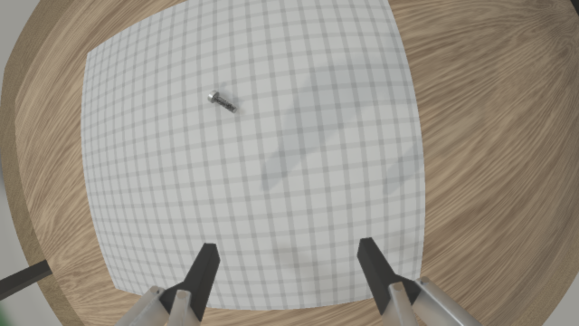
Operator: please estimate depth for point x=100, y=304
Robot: The depth is 17.7 centimeters.
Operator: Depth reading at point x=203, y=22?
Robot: About 14.7 centimeters.
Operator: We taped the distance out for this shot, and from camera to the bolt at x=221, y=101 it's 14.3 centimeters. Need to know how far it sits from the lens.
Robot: It's 14.3 centimeters, as stated.
